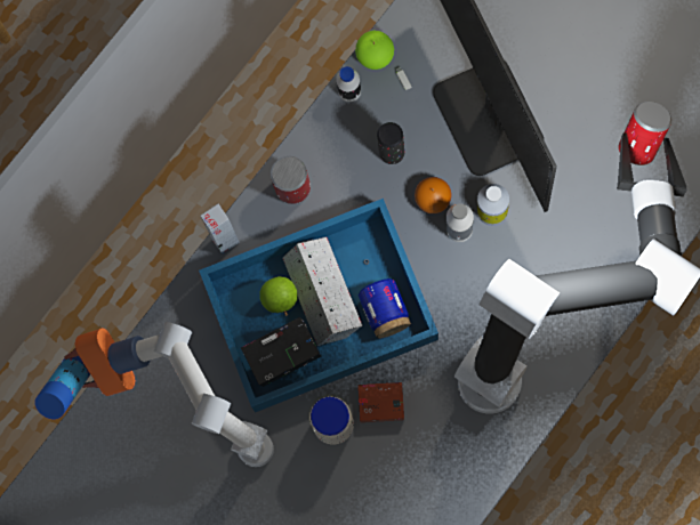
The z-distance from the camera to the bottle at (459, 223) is 3.83 m.
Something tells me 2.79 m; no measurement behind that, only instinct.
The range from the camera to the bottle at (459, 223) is 3.83 m.
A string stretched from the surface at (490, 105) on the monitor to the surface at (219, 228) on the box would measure 0.62 m.
